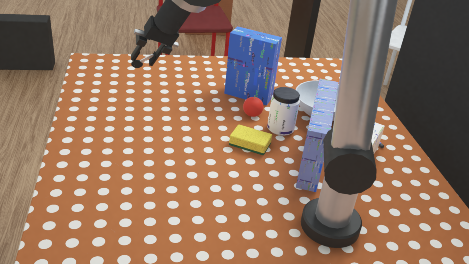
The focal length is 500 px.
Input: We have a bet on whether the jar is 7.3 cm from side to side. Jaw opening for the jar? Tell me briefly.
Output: That'd be about 7.8 cm.
